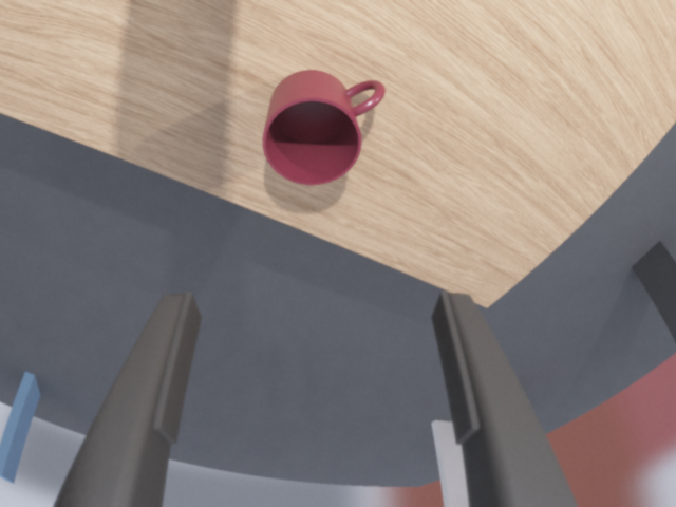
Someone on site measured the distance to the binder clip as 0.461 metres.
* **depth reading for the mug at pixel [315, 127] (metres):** 0.404
